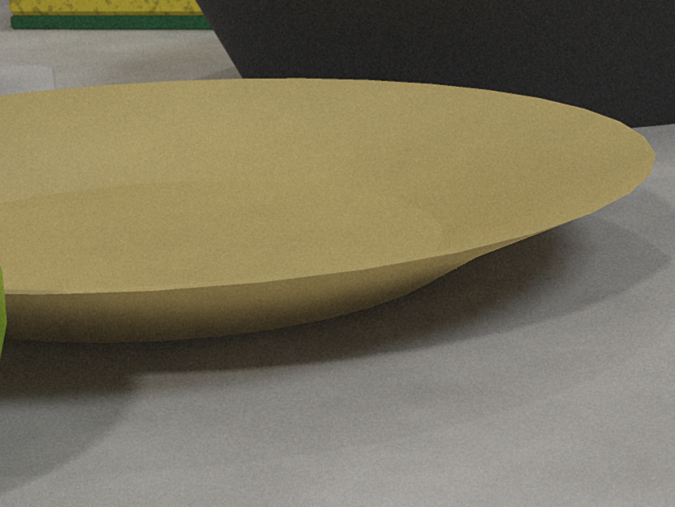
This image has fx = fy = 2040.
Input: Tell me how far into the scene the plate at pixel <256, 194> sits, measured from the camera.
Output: about 51.8 cm
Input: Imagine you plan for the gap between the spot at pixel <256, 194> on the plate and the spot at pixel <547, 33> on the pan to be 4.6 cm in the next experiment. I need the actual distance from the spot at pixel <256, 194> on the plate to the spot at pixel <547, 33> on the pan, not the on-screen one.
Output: about 11.5 cm
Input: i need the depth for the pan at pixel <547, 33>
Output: about 58.4 cm
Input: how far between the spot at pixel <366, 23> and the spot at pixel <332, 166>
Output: about 7.8 cm
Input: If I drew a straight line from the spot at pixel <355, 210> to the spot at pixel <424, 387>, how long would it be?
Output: about 12.3 cm
